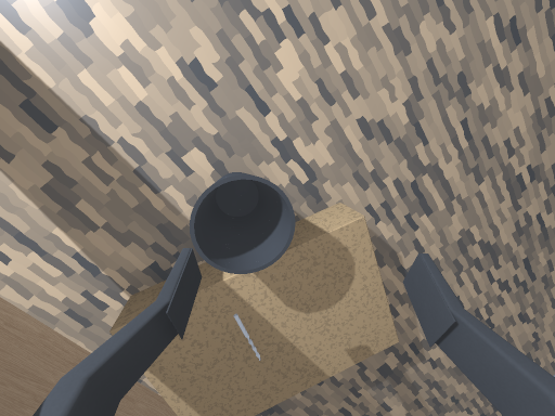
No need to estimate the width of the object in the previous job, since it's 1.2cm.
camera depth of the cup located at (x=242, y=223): 25.1cm
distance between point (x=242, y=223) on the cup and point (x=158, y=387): 18.2cm
